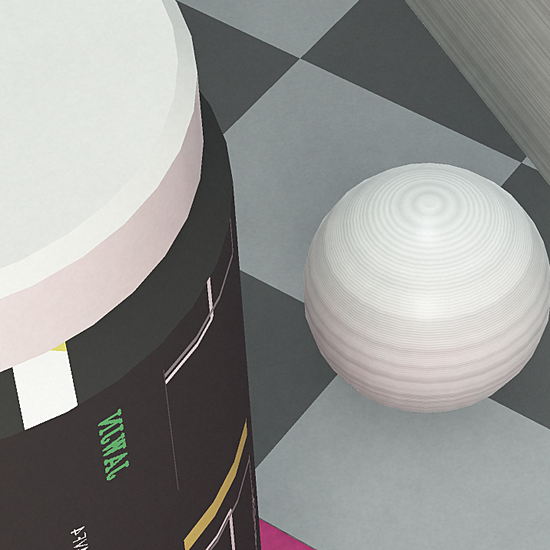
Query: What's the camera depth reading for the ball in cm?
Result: about 35.9 cm
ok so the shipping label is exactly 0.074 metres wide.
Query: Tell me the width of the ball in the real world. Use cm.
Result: about 4.2 cm
